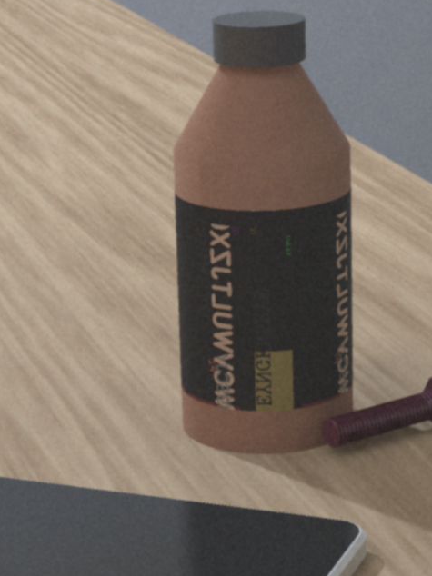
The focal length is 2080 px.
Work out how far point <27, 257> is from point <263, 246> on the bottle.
Approx. 26.7 centimetres
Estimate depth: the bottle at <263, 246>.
Approx. 66 centimetres
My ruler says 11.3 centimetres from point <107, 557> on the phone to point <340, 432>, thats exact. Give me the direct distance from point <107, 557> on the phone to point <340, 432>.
11.3 centimetres
